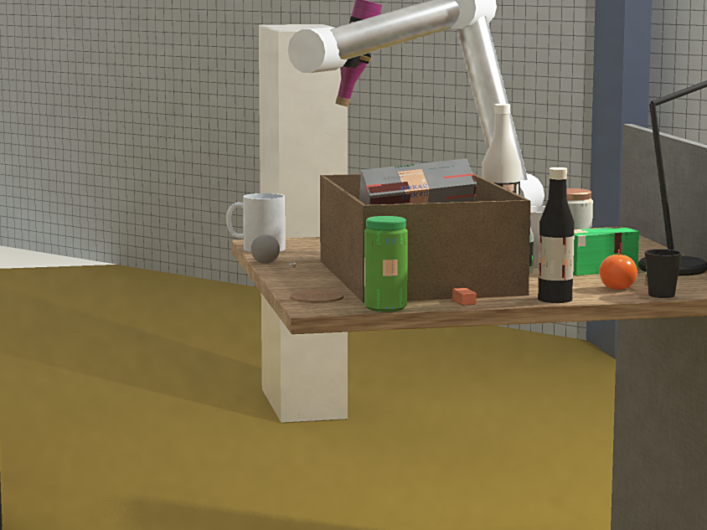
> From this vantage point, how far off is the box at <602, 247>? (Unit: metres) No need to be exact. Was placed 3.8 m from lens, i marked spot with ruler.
3.8
